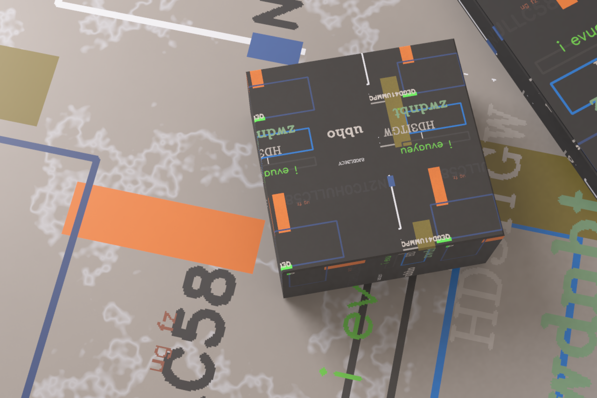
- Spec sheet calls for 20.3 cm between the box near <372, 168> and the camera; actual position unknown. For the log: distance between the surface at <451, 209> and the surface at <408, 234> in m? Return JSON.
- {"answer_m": 0.023}
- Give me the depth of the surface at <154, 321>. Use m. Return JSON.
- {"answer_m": 0.469}
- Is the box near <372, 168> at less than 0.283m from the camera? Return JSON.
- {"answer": false}
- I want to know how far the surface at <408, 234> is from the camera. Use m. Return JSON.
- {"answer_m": 0.432}
